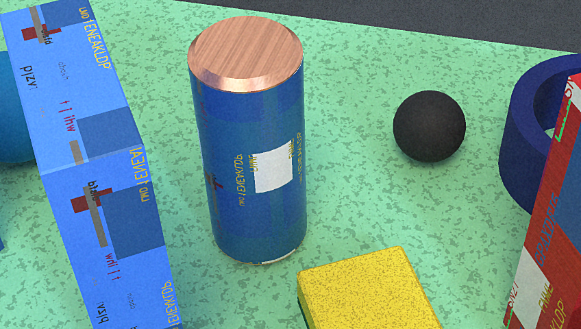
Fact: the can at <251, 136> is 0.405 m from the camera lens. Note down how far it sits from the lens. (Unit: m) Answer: 0.405 m
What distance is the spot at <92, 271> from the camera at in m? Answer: 0.338 m
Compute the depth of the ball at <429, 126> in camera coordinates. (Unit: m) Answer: 0.5 m
